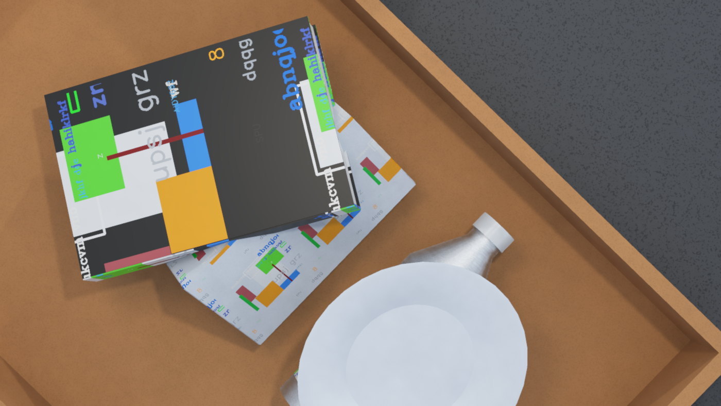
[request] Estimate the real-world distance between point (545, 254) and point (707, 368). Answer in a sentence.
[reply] Going straight from point (545, 254) to point (707, 368) covers 14.7 cm.
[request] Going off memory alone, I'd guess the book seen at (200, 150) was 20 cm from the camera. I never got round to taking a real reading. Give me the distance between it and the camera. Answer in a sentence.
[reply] The camera is separated from the book seen at (200, 150) by 82.6 cm.
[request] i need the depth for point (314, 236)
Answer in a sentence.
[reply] Measured from the camera, point (314, 236) is 85.4 cm away.
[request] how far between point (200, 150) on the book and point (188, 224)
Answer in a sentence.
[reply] The straight-line distance between point (200, 150) on the book and point (188, 224) is 5.2 cm.
